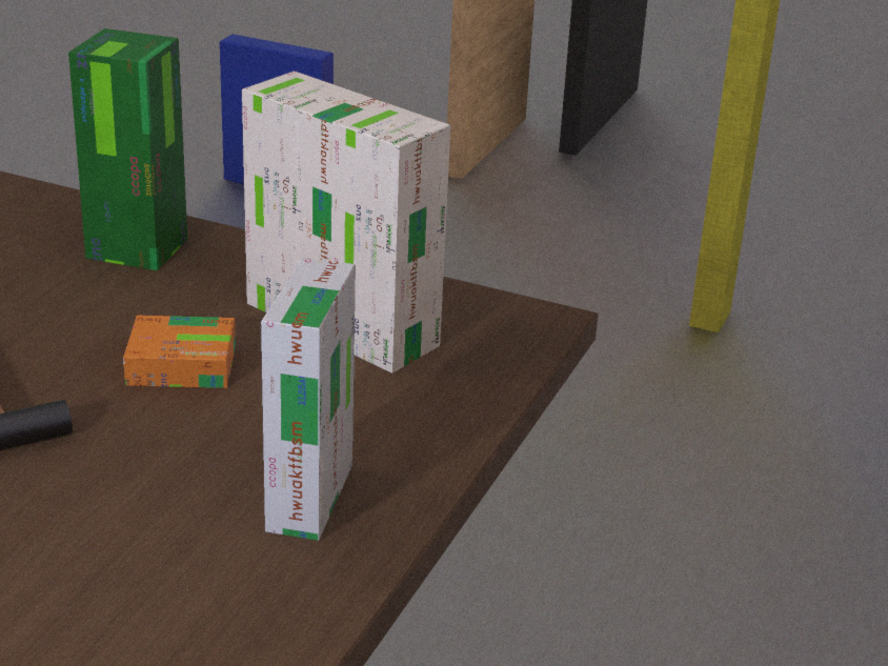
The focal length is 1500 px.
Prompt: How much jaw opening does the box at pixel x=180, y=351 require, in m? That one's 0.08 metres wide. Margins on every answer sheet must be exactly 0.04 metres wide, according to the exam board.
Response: 0.08

